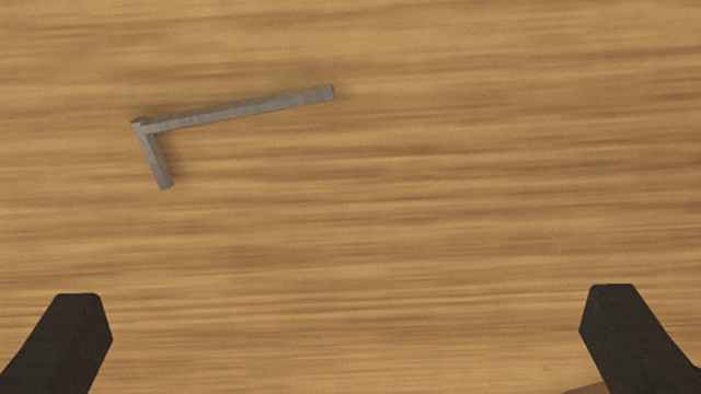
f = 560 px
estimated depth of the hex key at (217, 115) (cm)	10.1
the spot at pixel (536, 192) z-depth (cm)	11.3
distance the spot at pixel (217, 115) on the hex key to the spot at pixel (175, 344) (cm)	6.5
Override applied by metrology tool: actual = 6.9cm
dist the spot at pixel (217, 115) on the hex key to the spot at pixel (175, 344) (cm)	6.9
